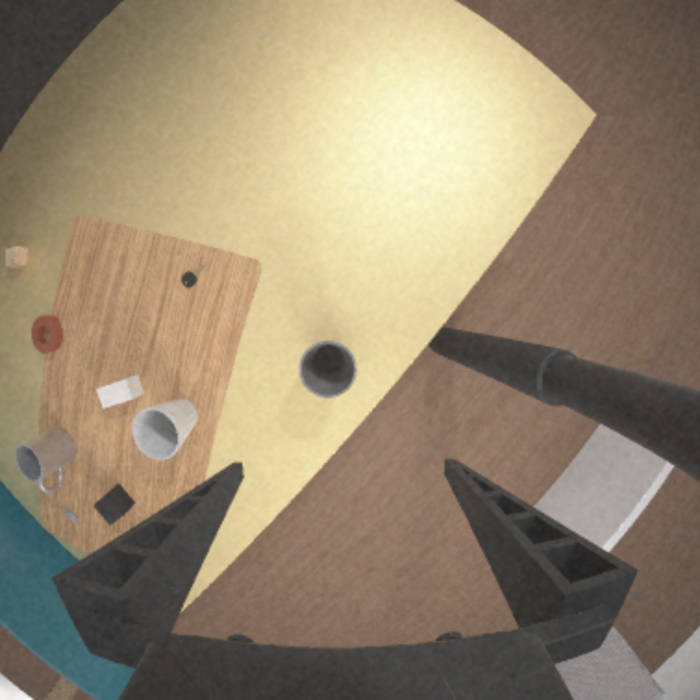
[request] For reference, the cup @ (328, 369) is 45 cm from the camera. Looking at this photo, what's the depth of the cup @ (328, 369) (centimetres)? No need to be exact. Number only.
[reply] 45
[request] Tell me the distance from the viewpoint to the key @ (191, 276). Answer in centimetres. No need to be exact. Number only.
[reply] 43
